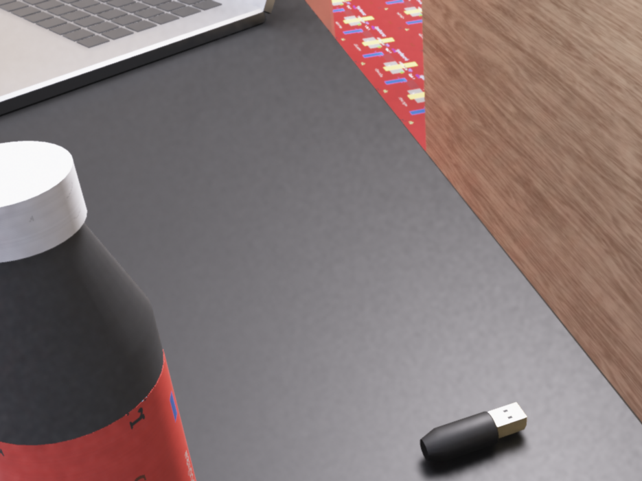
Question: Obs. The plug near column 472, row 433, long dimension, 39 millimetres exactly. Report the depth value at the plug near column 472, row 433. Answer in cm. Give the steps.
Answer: Actual size: about 3.9 cm (from the question)
Edges: (421, 450), (526, 415)
Size in pixels = sqrt((526 - 421)^2 + (450 - 415)^2) = 111 px
Focal length: about 900 px
Distance = focal length * actual size / size in pixels = 900 * 3.9 / 111 = 31.6 cm
